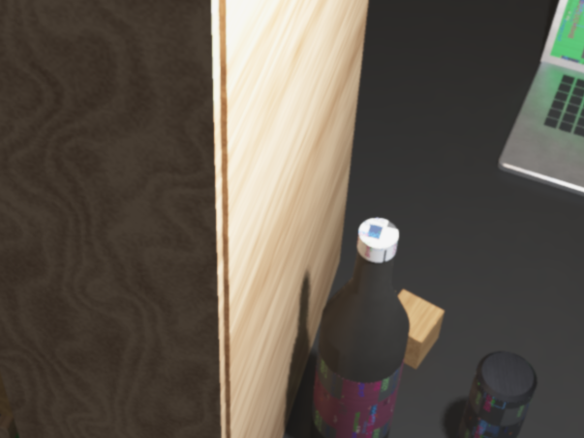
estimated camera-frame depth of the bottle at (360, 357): 85.1 centimeters
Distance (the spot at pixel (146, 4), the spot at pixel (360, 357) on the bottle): 47.6 centimeters
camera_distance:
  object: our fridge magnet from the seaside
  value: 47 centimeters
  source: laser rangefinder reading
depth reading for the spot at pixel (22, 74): 49.4 centimeters
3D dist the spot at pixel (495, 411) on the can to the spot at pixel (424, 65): 62.3 centimeters
